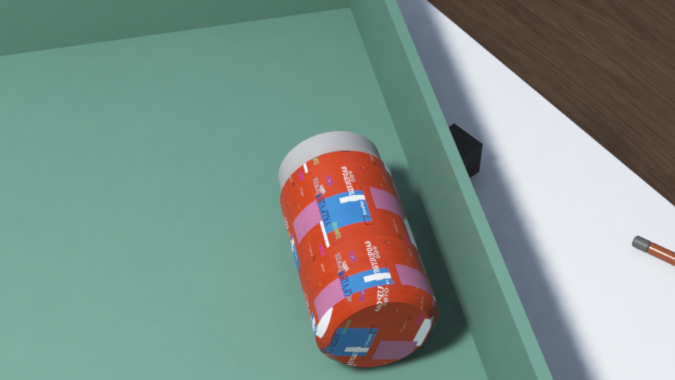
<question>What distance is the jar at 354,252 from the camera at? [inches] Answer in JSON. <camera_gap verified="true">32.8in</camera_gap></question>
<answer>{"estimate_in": 32.8}</answer>
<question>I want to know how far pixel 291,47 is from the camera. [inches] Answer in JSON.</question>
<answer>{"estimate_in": 43.4}</answer>
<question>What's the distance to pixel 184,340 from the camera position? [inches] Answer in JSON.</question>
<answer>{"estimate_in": 34.9}</answer>
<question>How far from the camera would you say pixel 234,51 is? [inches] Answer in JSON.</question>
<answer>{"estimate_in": 43.2}</answer>
